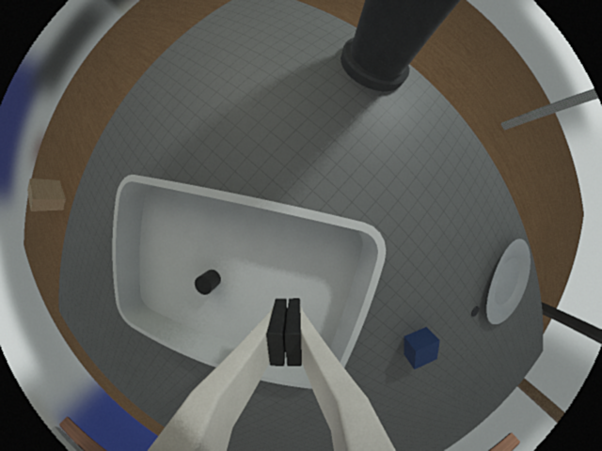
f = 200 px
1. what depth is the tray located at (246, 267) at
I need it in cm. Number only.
21.1
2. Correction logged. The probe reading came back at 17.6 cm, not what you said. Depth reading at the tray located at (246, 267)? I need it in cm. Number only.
17.6
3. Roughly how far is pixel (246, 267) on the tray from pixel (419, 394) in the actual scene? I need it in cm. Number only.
32.2
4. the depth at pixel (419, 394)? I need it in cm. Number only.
19.4
